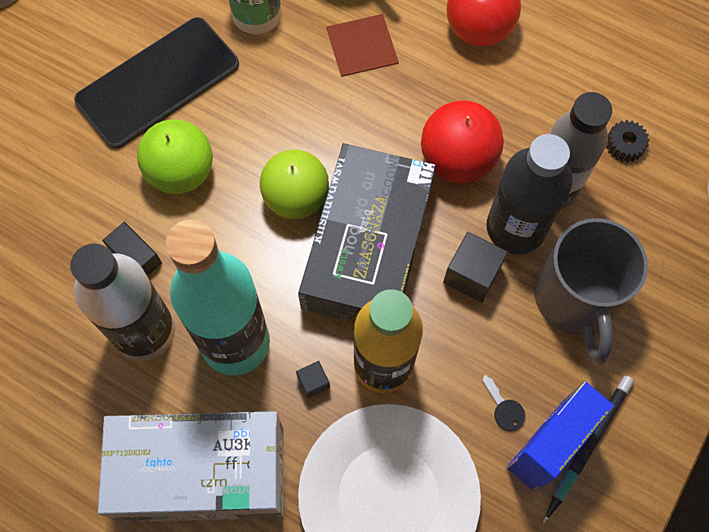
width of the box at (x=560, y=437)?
3.1 centimetres or so.
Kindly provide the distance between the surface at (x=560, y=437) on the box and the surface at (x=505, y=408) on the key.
Approximately 9.3 centimetres.
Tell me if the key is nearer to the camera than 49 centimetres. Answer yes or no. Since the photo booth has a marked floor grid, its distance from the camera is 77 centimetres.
no
